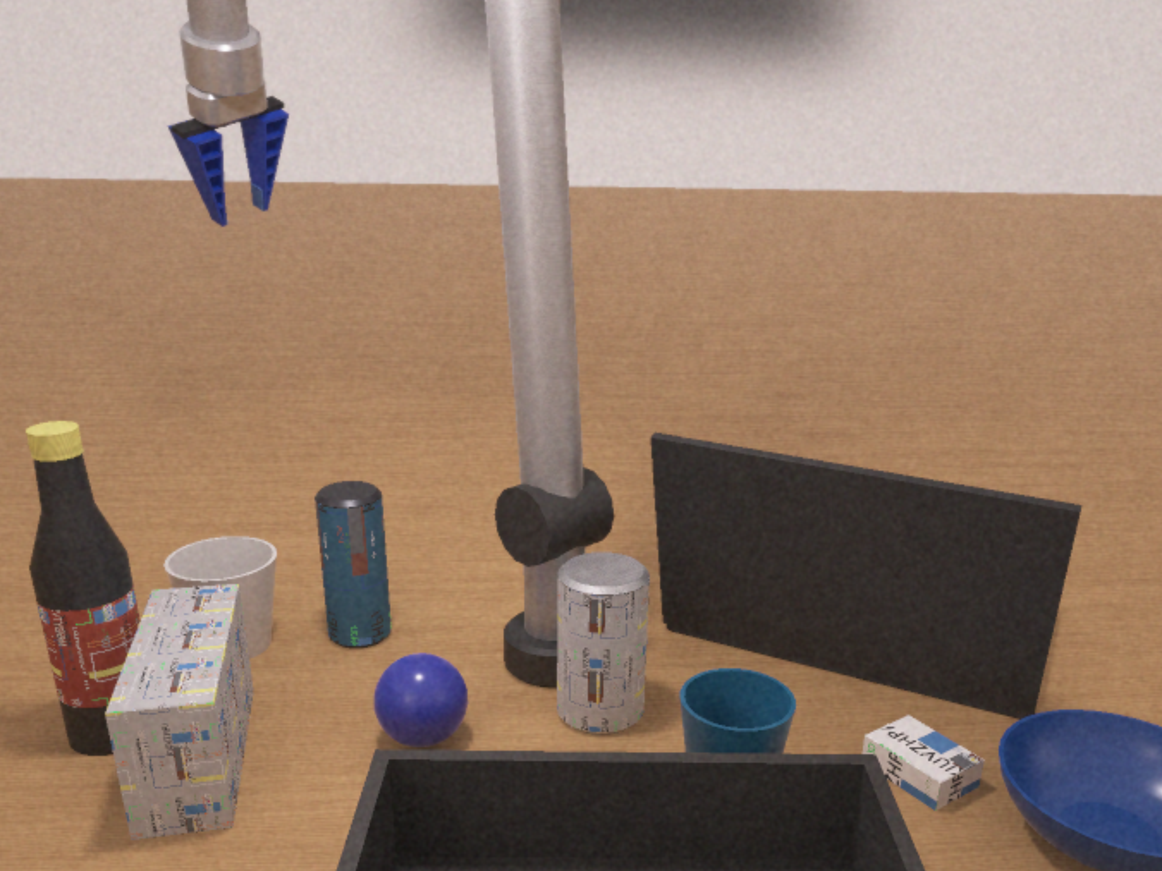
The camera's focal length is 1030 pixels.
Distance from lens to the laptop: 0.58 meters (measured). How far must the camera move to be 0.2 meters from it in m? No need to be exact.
0.38 meters

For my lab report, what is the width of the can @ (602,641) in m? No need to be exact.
0.05 meters

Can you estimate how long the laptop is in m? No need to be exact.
0.23 meters

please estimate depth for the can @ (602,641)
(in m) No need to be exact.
0.54 meters

